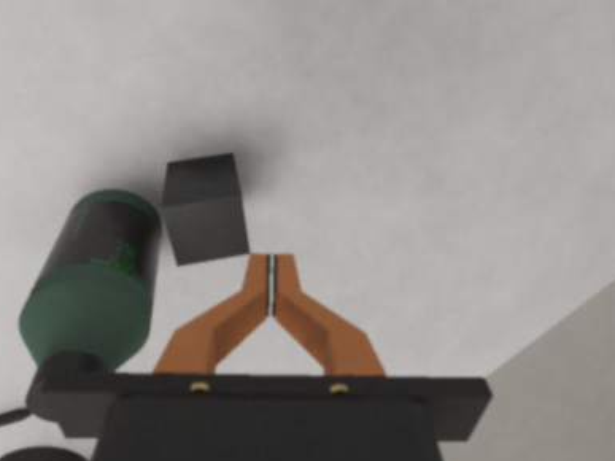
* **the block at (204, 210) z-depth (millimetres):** 220
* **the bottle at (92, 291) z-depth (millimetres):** 188
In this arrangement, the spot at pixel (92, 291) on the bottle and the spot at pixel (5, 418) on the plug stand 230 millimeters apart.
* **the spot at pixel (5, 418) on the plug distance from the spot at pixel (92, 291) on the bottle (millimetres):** 230
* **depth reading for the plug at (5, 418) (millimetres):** 316
